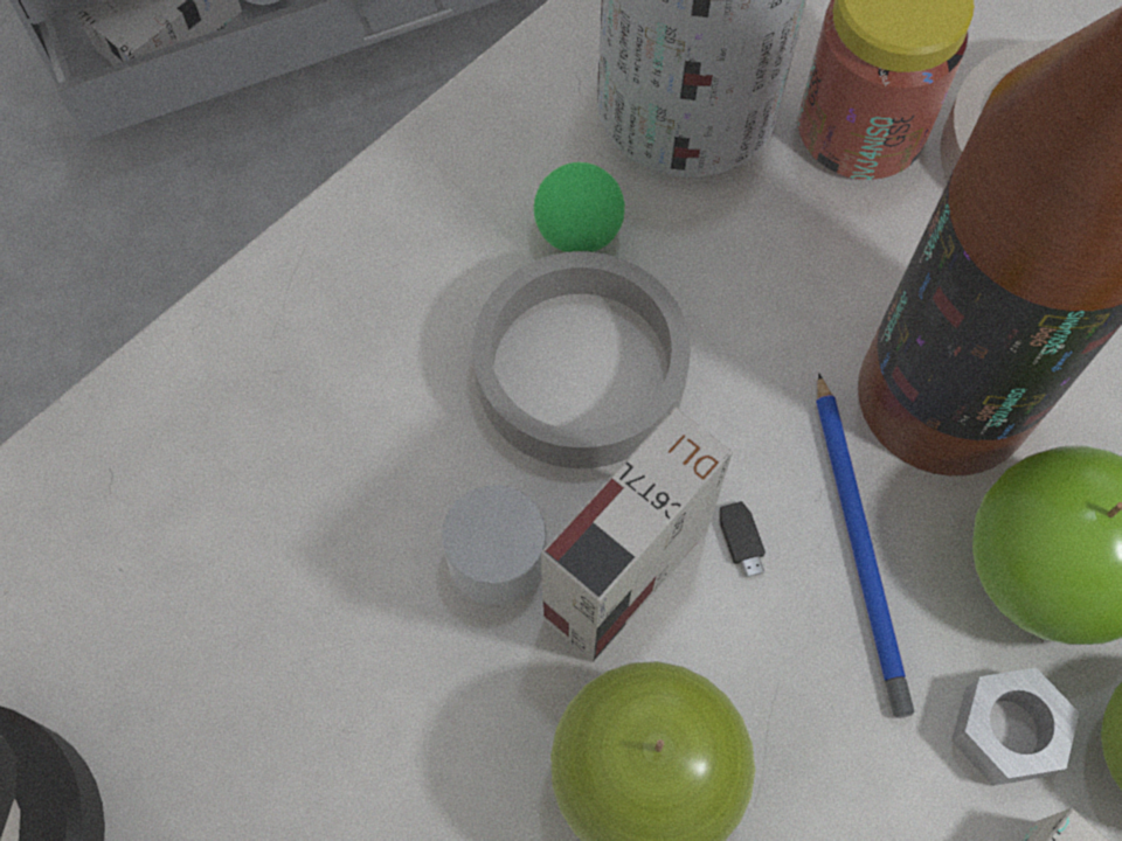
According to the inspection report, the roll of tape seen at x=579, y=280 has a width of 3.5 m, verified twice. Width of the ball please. about 1.6 inches
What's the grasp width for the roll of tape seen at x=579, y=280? Roughly 3.5 inches. The 3.5 m figure must have the wrong number or unit.
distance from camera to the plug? about 22 inches
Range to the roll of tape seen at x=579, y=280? about 23.5 inches
